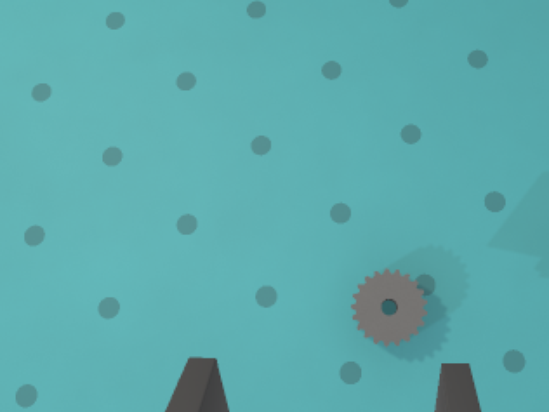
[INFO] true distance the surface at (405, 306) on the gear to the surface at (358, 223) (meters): 0.042
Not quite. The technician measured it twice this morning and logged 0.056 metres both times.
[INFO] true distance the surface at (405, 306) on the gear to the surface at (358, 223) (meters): 0.056
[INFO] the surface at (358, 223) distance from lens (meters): 0.291
